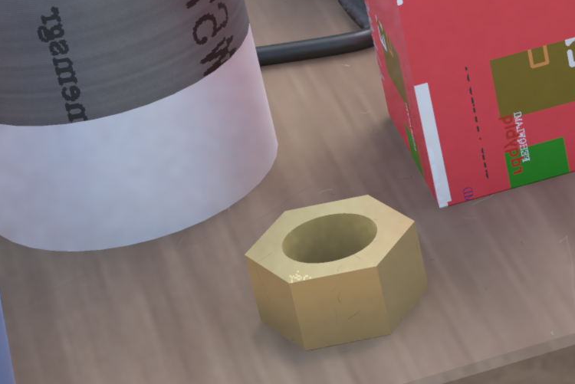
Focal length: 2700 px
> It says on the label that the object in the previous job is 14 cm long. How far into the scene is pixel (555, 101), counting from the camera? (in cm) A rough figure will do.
73 cm
